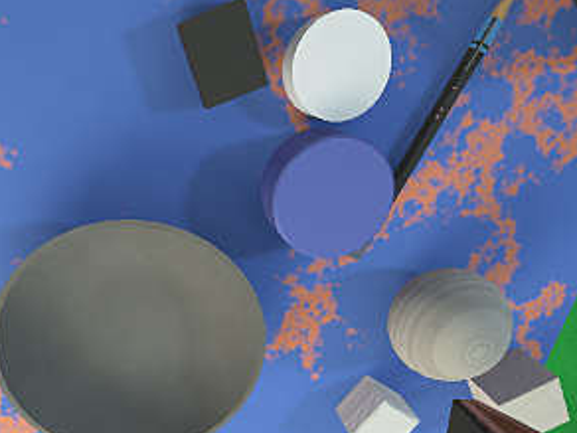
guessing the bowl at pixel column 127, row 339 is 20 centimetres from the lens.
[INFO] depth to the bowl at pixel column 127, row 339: 25 centimetres
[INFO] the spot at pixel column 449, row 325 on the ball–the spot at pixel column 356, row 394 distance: 8 centimetres
